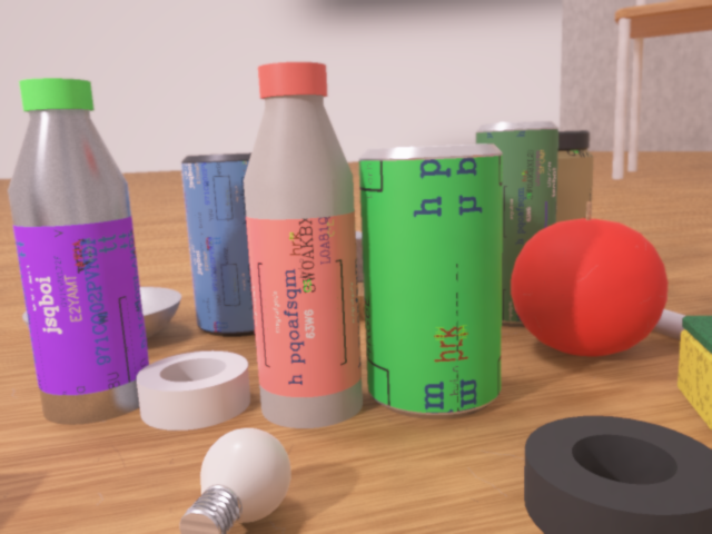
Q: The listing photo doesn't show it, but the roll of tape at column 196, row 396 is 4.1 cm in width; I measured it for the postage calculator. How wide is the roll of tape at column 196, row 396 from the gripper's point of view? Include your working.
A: Actual size = 4.1 cm (your figure)
So the width is 4.1 cm.
